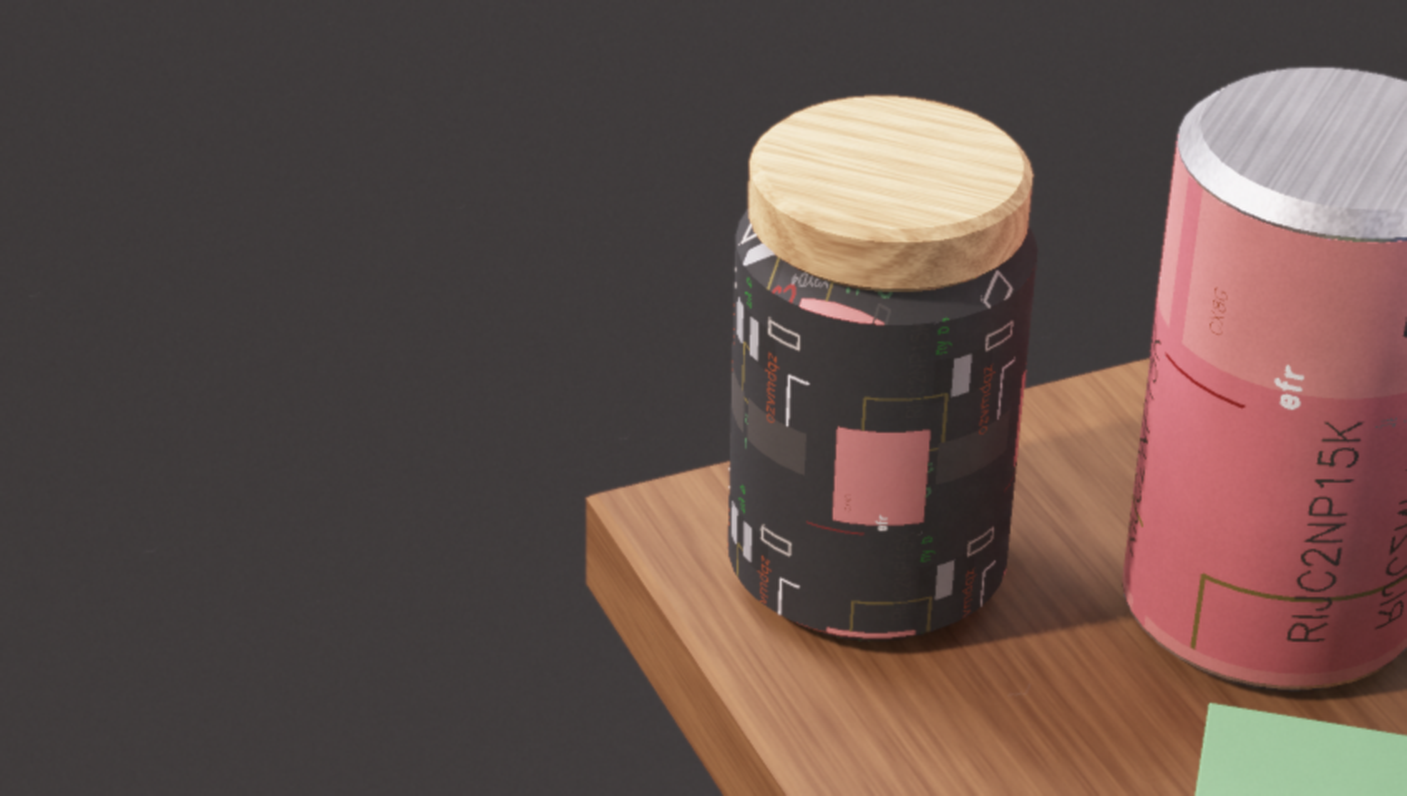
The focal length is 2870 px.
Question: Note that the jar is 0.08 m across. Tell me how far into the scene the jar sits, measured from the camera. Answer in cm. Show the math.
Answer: True size ≈ 8.0 cm (your figure)
Opposite edges: (732, 364), (1024, 373)
Size in the image = √((1024 − 732)² + (373 − 364)²) = 292 px
Depth = focal length × true size ÷ size in the image = 2870 × 8.0 ÷ 292 = 78.6 cm
